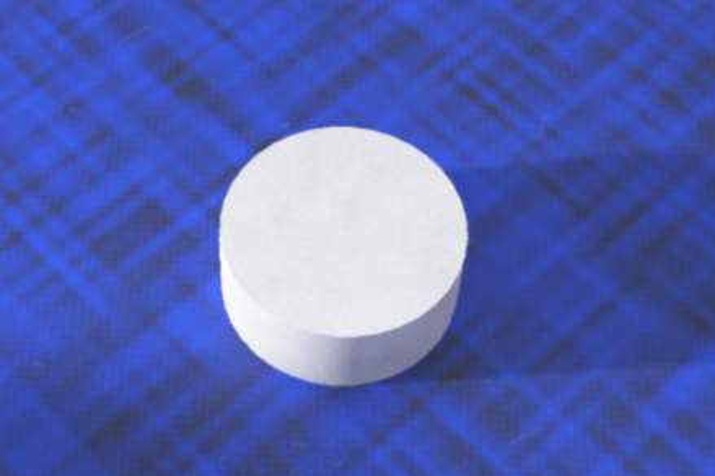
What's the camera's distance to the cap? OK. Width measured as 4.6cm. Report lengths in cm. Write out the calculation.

Real size = 4.6 cm (your figure)
Edge pixels: (222, 255), (463, 255)
Size in pixels = 463 - 222 = 241 px
Focal length: about 1670 px
Depth = focal length * real size / size in pixels = 1670 * 4.6 / 241 = 31.9 cm
